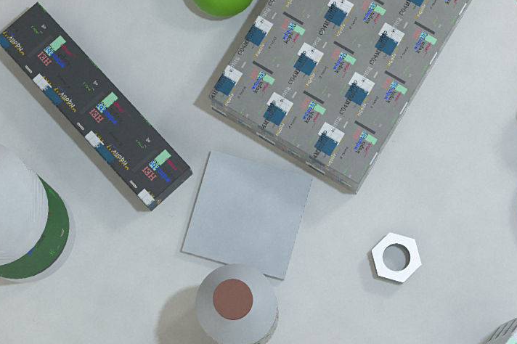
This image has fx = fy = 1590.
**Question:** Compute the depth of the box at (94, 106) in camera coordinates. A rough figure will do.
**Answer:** 1.4 m.

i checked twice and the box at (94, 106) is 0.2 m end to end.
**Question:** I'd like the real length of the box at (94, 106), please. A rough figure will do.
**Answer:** 0.2 m.

